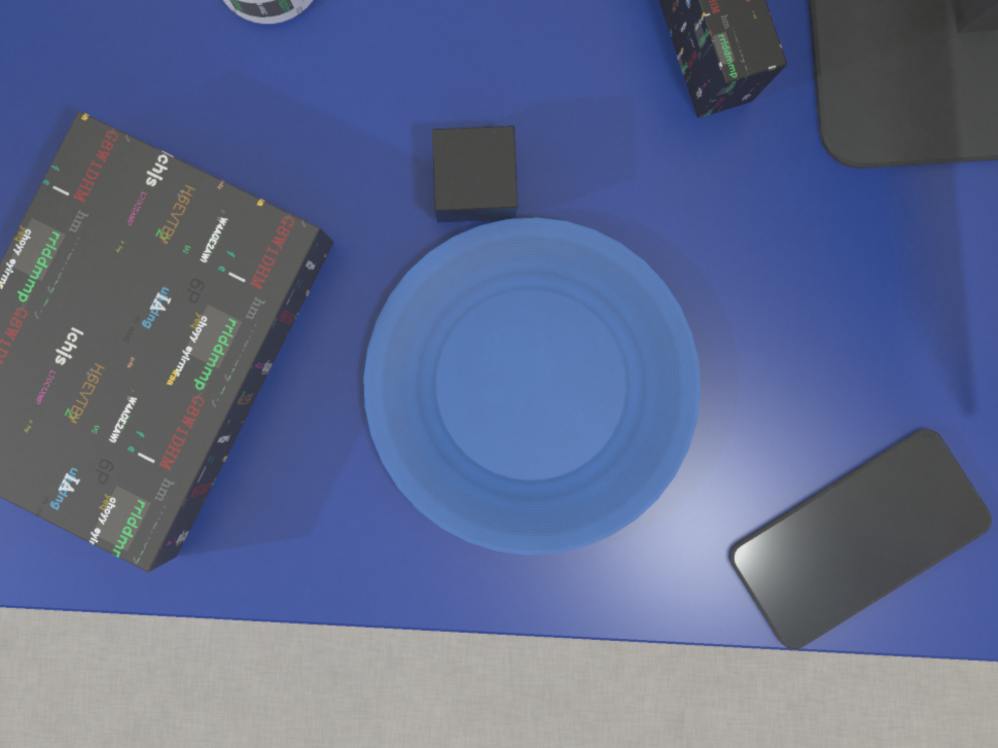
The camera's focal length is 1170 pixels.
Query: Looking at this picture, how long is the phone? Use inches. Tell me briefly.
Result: Roughly 6.1in.
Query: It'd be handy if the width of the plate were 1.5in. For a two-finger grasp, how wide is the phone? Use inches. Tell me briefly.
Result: 3in wide.
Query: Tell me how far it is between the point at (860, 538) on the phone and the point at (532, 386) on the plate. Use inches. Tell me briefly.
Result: ~8.9in
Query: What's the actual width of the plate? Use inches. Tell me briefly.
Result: Looks like 8.3in.
